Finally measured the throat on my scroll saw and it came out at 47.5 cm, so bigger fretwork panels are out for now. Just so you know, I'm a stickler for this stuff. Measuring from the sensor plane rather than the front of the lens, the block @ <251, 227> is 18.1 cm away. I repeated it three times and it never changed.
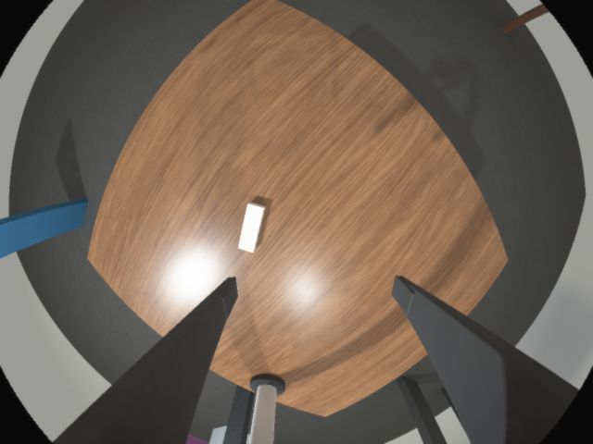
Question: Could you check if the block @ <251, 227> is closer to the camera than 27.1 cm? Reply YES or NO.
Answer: YES

